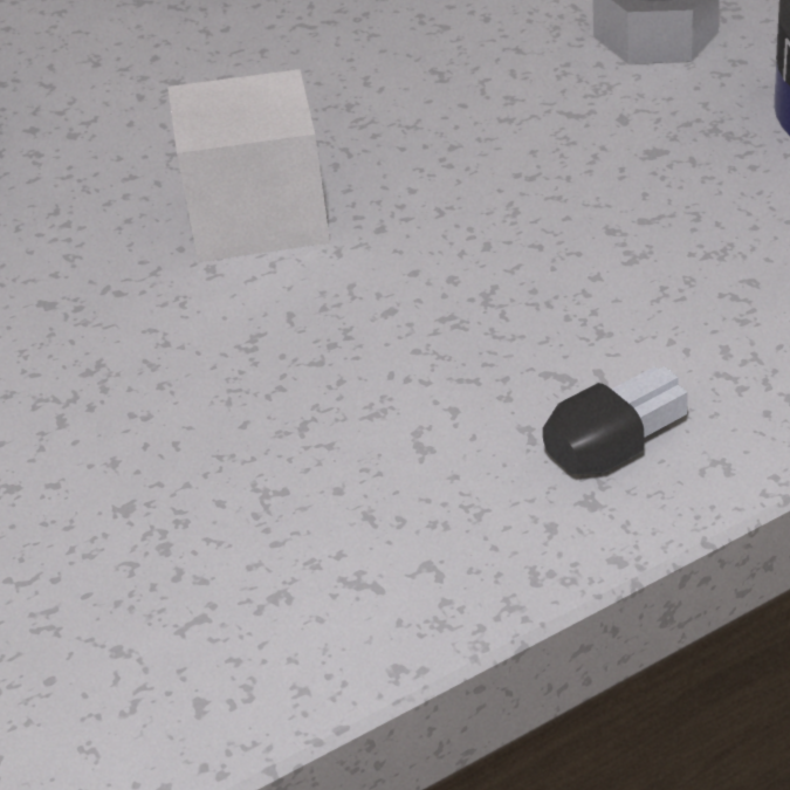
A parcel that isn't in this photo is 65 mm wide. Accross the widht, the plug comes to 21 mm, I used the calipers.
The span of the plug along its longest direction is 38 mm.
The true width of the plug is 21 mm.
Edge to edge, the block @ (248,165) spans 37 mm.
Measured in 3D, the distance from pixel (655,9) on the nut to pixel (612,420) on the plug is 195 mm.
